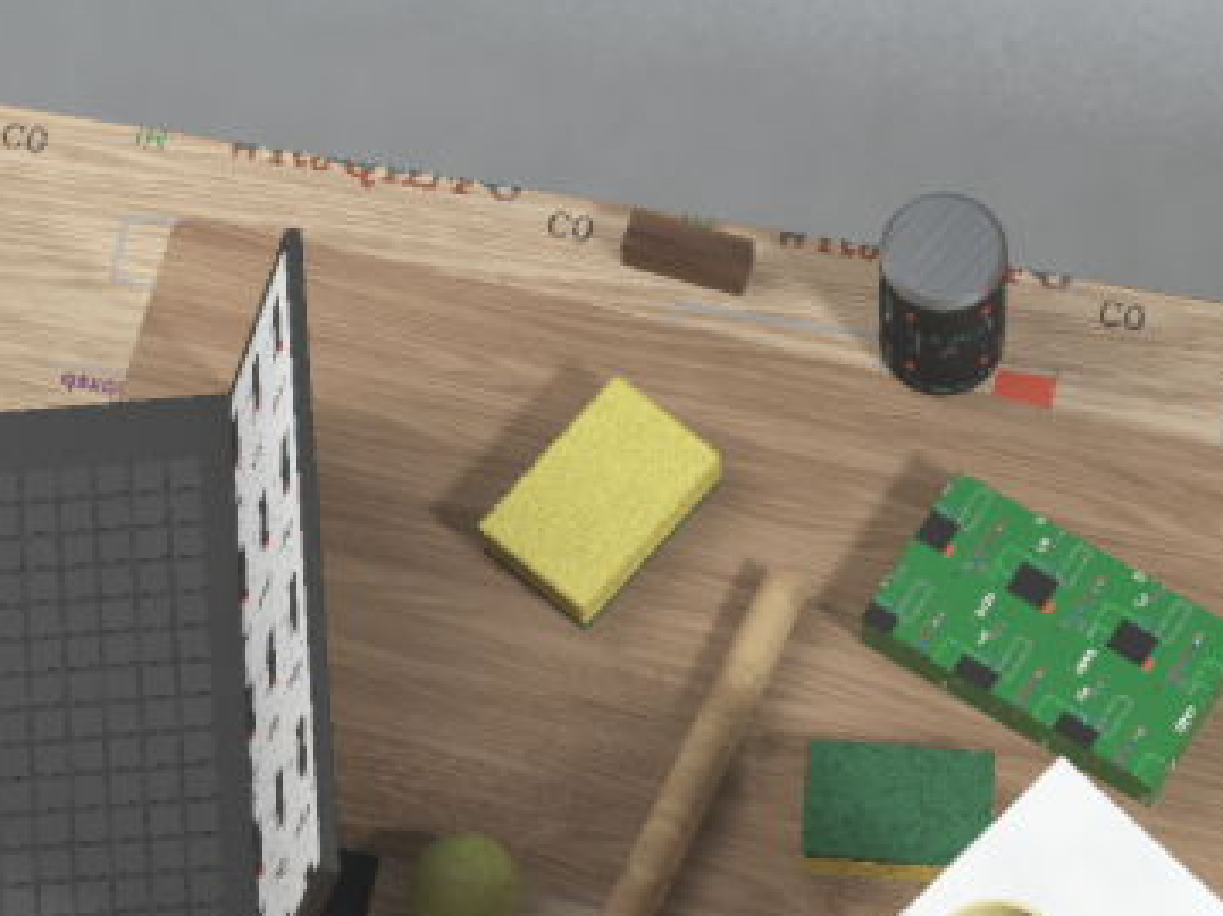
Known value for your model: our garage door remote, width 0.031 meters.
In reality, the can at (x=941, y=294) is 0.06 meters wide.
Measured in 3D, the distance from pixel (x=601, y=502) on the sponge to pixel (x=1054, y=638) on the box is 0.25 meters.
